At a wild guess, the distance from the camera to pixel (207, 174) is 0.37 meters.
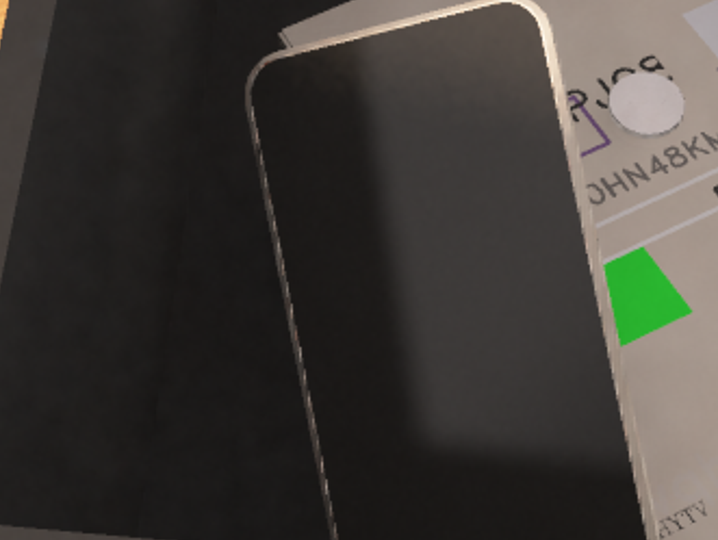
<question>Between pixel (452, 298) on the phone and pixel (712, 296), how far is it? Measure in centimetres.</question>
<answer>~7.3 centimetres.</answer>
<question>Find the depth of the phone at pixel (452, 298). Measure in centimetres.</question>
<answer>~45.3 centimetres.</answer>
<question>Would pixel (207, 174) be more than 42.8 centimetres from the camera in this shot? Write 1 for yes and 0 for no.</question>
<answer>1</answer>
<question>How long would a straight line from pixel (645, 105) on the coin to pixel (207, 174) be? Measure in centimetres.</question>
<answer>~14.2 centimetres.</answer>
